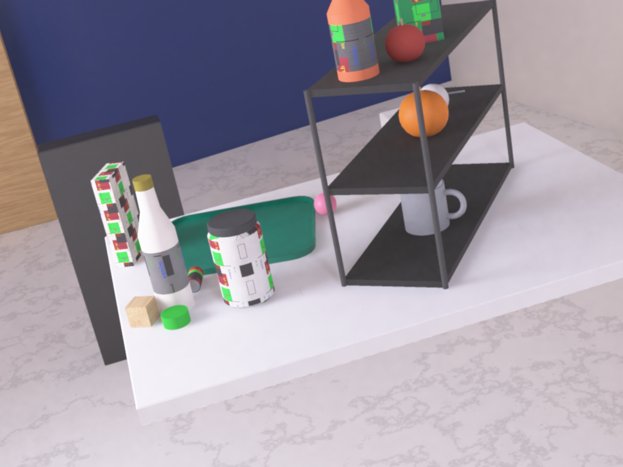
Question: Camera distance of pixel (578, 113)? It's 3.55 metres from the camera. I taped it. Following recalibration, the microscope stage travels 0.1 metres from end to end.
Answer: 3.55 metres from the camera.

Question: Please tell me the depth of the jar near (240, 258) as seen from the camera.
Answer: 1.15 metres.

